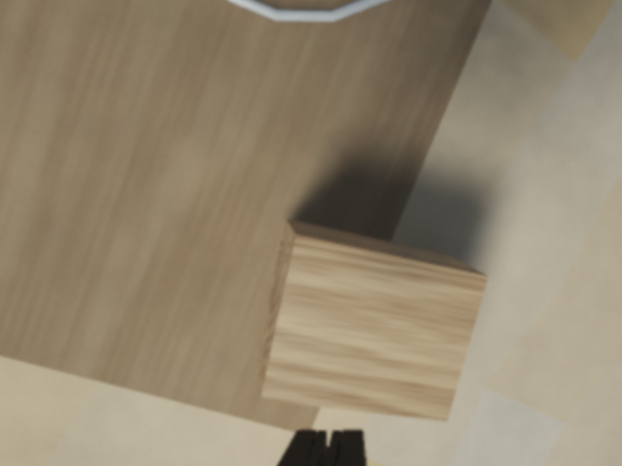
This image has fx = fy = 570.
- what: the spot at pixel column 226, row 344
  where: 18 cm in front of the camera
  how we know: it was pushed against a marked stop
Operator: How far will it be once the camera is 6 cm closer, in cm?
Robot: 12 cm.
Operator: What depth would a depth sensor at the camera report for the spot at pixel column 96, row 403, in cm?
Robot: About 17.8 cm.
